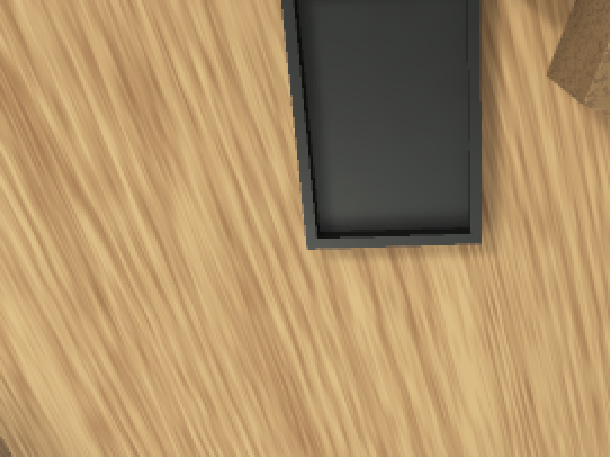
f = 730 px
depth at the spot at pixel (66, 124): 0.396 meters
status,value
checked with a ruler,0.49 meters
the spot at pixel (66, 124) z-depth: 0.49 meters
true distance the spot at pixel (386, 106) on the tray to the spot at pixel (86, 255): 0.225 meters
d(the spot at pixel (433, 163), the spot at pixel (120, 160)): 0.199 meters
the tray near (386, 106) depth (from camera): 0.448 meters
